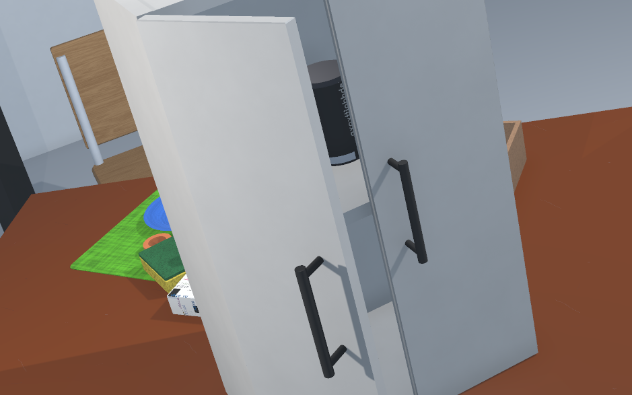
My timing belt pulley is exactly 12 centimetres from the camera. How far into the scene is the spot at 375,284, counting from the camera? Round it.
143 centimetres
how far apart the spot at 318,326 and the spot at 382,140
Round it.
23 centimetres
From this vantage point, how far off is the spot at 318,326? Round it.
97 centimetres
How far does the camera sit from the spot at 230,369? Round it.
127 centimetres
